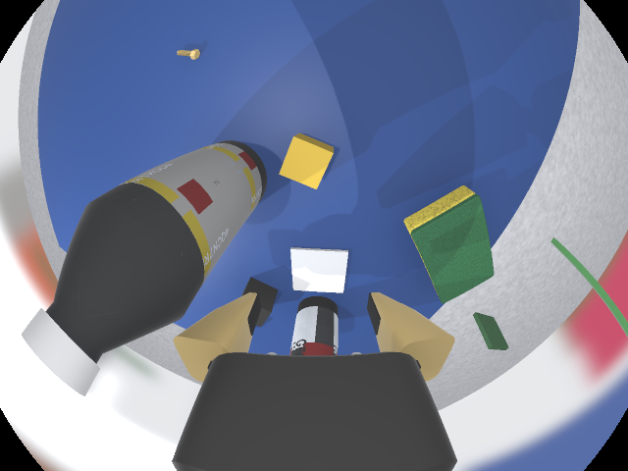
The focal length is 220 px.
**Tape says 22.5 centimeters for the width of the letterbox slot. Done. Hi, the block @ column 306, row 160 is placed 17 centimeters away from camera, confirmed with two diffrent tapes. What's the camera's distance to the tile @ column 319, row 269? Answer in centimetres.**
26.5 centimeters

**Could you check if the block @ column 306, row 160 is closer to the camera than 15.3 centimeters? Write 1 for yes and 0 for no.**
0

